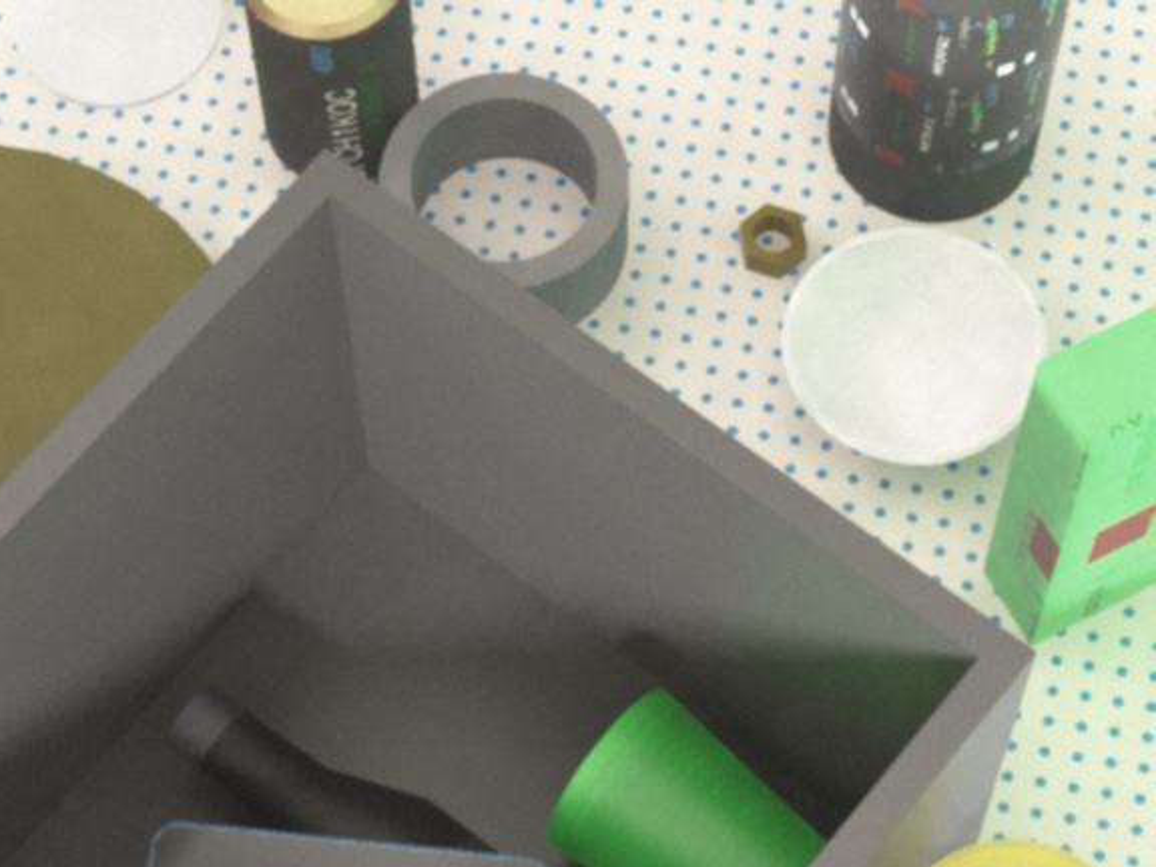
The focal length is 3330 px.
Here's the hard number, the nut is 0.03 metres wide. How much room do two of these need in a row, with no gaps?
0.06 metres
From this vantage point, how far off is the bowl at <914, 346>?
1.53 metres
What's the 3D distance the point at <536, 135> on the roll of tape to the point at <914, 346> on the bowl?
0.2 metres
